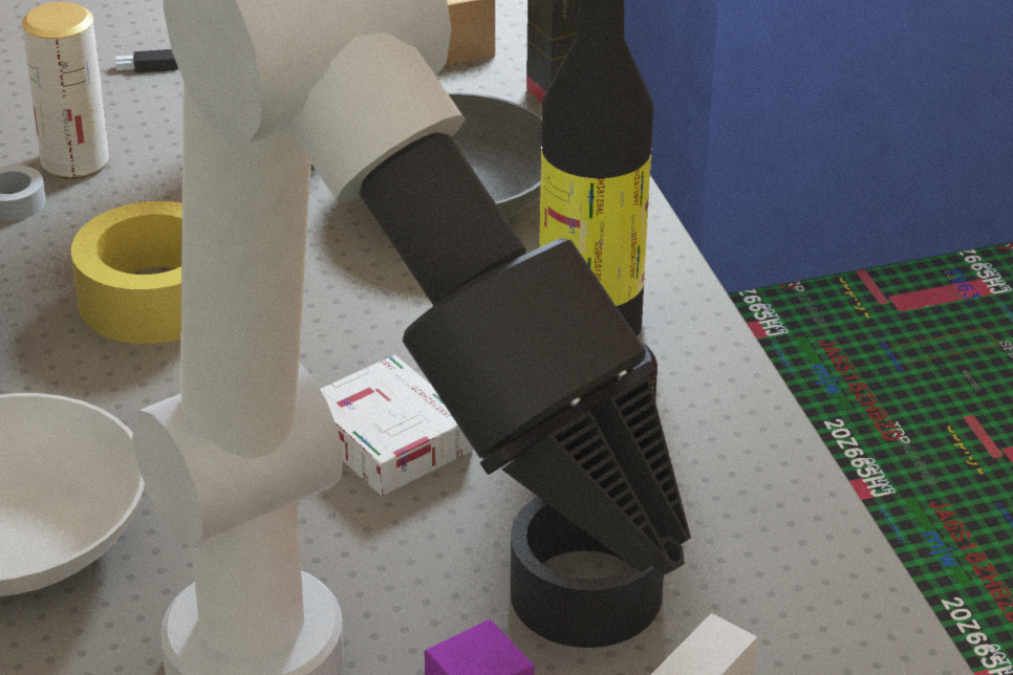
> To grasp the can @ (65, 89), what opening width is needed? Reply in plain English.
5 cm, roughly.
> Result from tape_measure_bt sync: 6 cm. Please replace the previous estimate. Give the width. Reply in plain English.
Based on your figure, 6 cm.
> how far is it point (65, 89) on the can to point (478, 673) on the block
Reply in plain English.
I get 76 cm.
